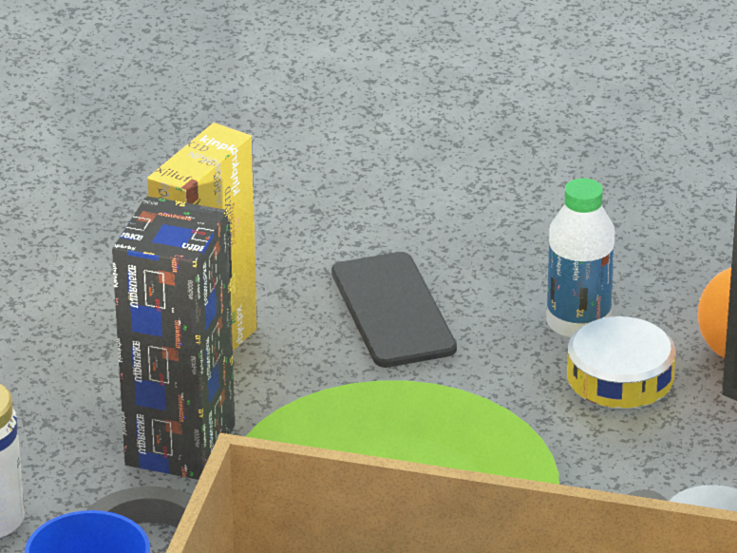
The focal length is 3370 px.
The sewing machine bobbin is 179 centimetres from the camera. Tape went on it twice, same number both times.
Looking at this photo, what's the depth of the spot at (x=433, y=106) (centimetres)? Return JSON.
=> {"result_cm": 302}
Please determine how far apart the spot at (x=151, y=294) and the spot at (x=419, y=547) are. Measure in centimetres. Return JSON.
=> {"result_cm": 30}
